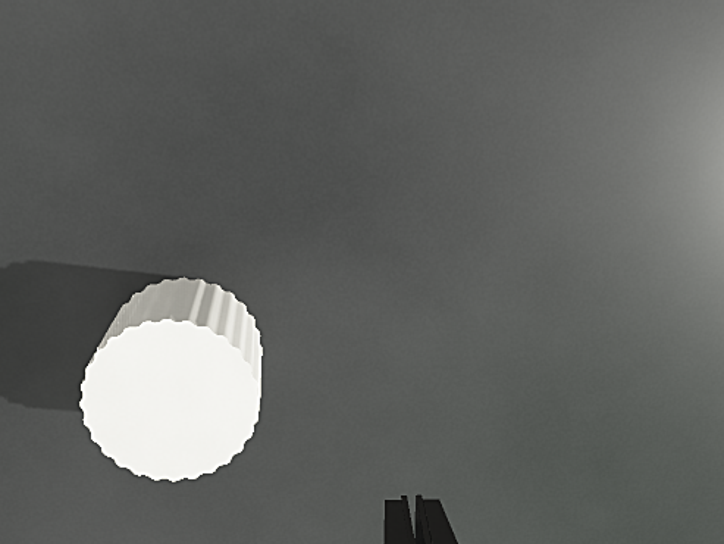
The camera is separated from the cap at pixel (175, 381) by 142 millimeters.
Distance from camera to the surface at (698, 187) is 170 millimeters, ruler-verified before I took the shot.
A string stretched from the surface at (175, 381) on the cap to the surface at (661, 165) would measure 110 millimeters.
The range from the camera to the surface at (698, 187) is 170 millimeters.
